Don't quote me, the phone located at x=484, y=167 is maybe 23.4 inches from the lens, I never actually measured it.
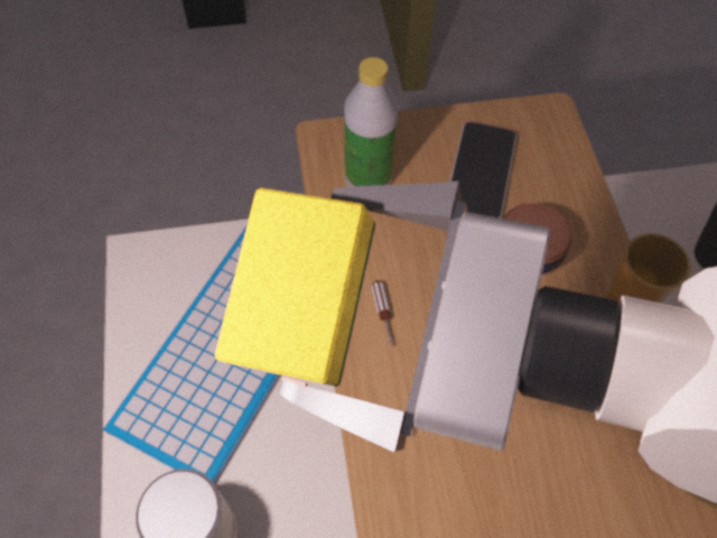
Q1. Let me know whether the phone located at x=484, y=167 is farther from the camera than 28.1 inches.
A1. Yes.

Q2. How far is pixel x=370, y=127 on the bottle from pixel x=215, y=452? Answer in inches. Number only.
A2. 15.2

